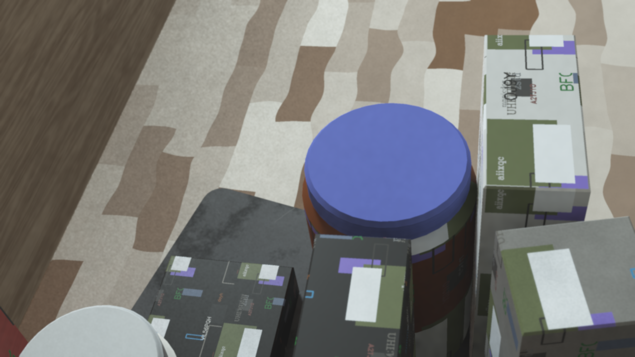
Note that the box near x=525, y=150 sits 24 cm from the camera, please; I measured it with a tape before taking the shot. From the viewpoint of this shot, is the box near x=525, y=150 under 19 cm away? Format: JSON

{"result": false}

